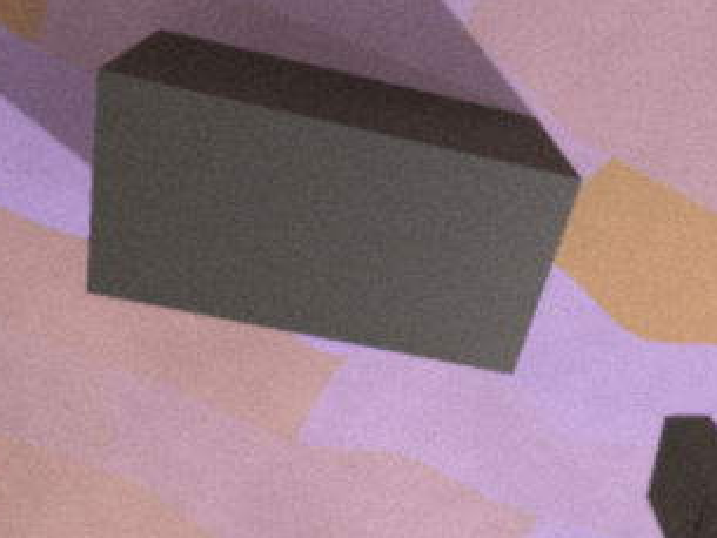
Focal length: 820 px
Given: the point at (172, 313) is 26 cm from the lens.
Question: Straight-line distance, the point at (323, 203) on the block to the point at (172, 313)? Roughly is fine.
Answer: 10 cm

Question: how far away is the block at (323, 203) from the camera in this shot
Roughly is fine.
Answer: 18 cm

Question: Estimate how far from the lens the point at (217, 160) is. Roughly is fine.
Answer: 18 cm

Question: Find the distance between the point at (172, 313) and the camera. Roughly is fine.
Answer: 26 cm

